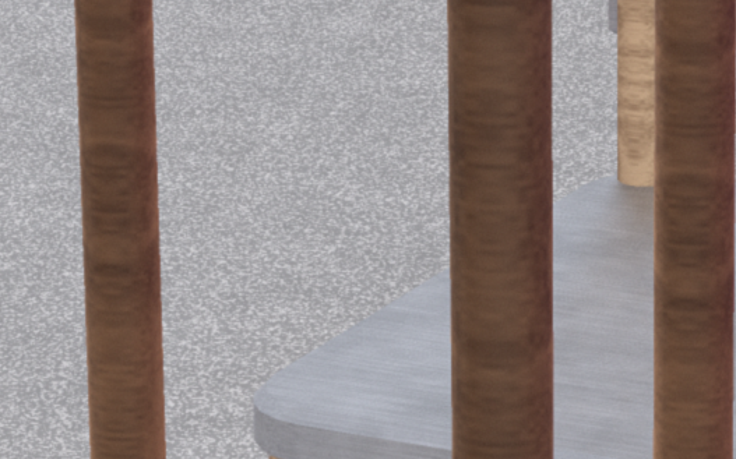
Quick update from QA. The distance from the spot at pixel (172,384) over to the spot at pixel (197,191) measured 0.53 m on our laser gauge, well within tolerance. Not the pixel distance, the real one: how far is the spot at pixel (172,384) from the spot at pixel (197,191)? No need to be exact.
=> 0.53 m
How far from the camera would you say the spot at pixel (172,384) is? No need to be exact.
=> Roughly 3.35 m
